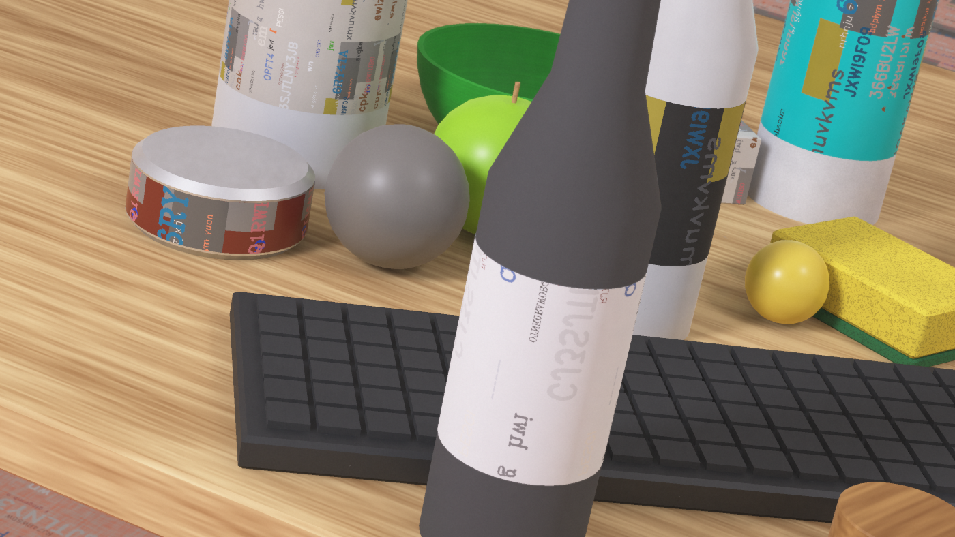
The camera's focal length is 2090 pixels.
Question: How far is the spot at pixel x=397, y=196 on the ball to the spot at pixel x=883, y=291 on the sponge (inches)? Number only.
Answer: 9.2

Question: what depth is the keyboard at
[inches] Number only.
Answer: 32.6

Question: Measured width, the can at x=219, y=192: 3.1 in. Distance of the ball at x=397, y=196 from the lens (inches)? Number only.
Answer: 34.6

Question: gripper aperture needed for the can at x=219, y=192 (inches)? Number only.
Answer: 3.1

